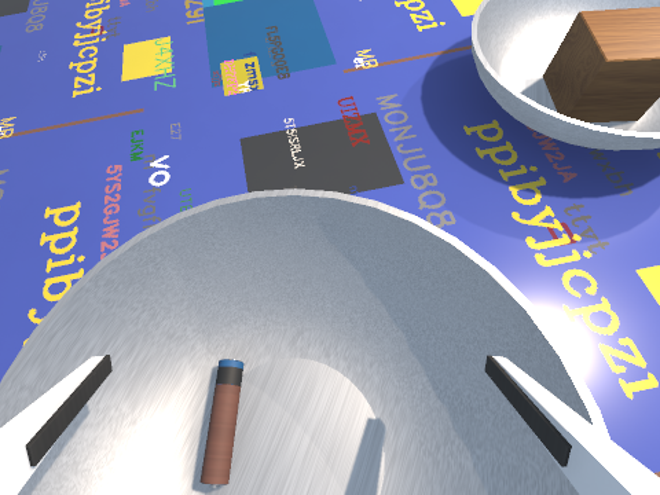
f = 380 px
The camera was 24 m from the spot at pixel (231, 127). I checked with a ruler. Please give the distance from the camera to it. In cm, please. Roughly 24 cm. The 24 m figure must have the wrong number or unit.
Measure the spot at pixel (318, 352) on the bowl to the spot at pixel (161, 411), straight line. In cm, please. 7 cm
